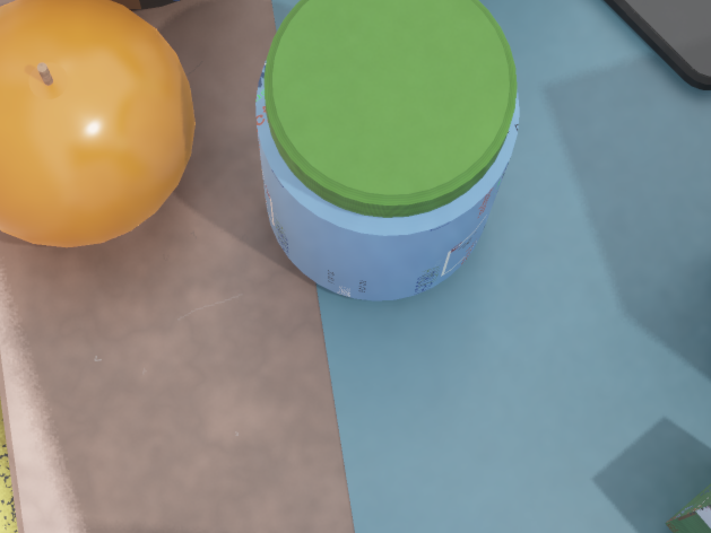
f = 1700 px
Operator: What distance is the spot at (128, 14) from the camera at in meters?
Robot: ~0.456 meters
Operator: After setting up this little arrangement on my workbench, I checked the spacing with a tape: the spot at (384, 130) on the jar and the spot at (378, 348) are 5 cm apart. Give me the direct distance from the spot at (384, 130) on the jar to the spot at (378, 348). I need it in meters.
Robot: 0.05 meters
